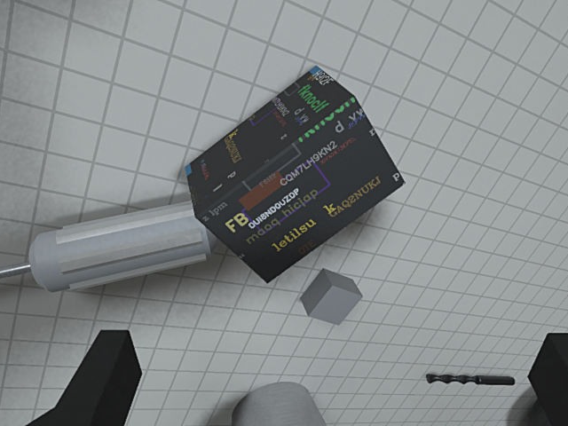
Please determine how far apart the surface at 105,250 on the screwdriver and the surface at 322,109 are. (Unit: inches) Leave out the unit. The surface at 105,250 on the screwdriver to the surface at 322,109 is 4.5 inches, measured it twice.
4.5

